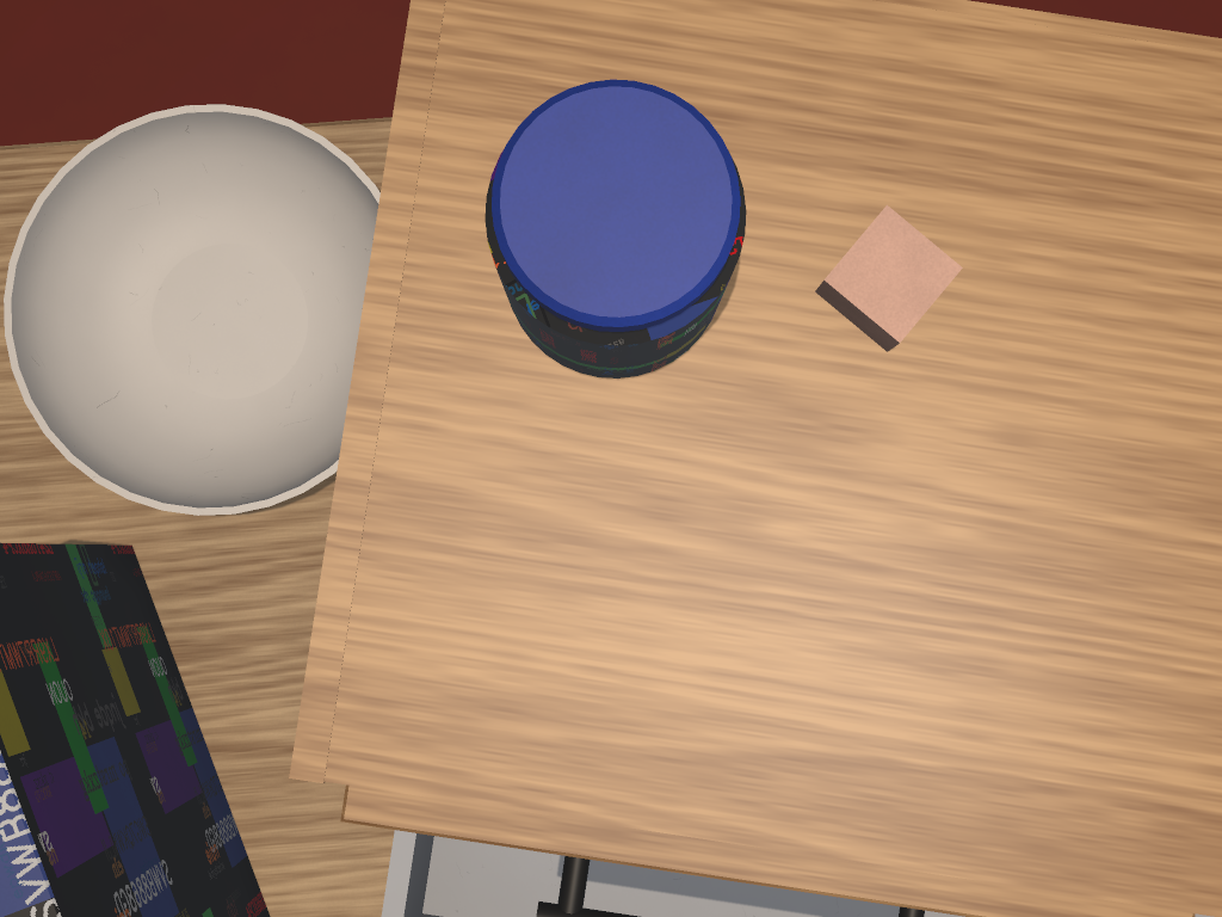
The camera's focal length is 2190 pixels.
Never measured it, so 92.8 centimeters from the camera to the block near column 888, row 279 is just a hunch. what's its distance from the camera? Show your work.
Actual size: about 2.6 cm
Endpoints: (851, 248), (926, 311)
Size in pixels = sqrt((926 - 851)^2 + (311 - 248)^2) = 98 px
Distance = focal length * actual size / size in pixels = 2190 * 2.6 / 98 = 58.1 cm
